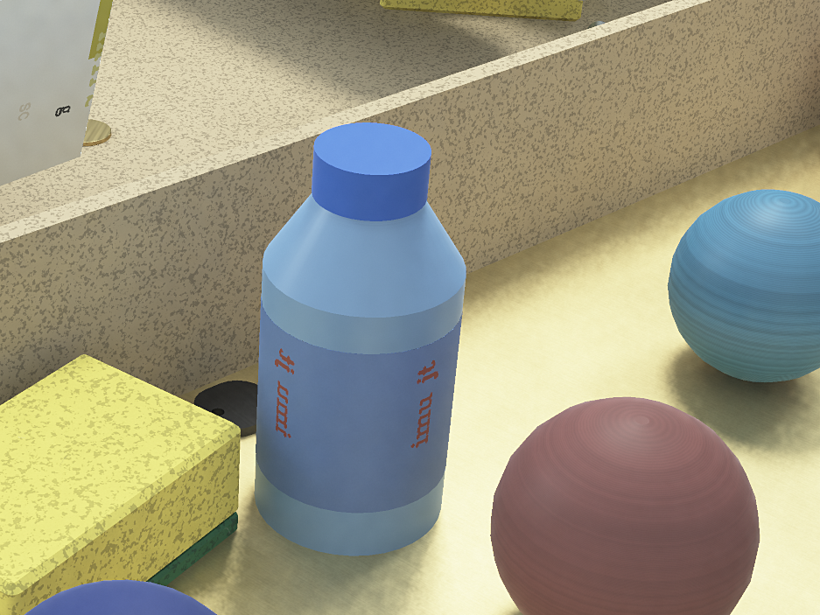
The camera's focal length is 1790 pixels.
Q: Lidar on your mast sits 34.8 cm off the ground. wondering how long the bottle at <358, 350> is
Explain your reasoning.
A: Depth ≈ 47.8 cm
Edges: (348, 555), (372, 123)
Size in pixels = √((372 − 348)² + (555 − 123)²) = 433 px
Real size = depth × size in pixels / focal length = 47.8 × 433 / 1790 = 11.6 cm
